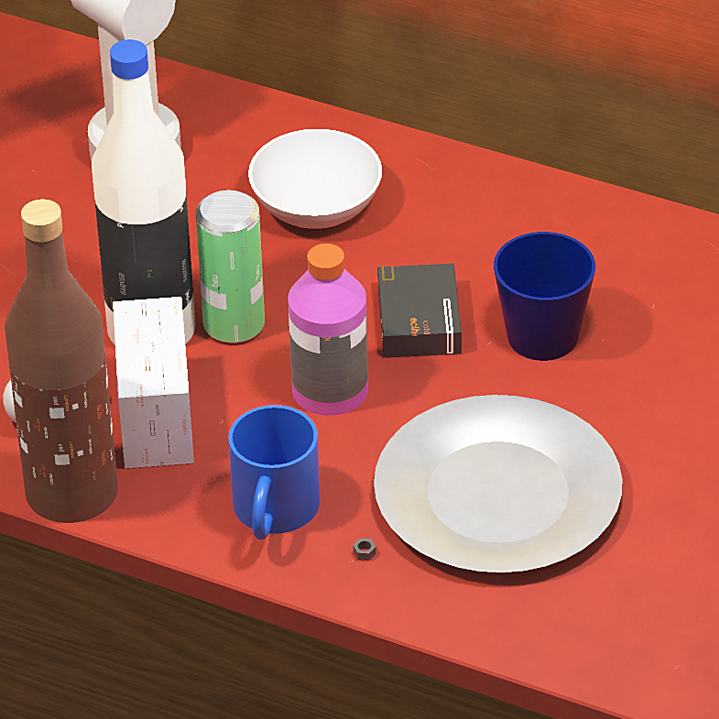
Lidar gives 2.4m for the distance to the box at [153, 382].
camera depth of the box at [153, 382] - 2.4m.
